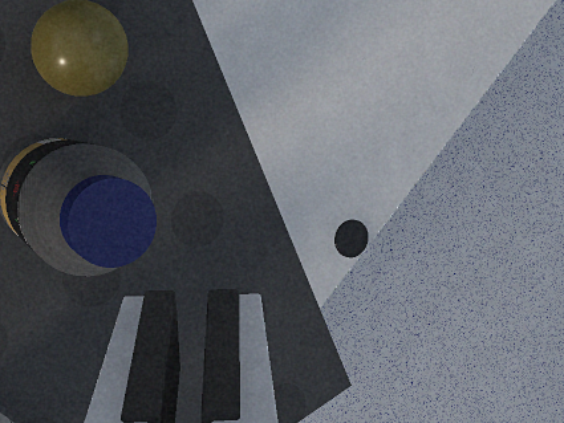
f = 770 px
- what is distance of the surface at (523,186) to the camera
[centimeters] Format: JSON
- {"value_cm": 130.4}
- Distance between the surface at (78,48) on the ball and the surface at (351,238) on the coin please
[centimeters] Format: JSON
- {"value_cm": 18.3}
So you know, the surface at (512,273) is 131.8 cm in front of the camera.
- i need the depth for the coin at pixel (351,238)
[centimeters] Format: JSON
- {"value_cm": 41.8}
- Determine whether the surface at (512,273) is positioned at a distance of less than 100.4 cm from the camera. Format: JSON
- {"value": false}
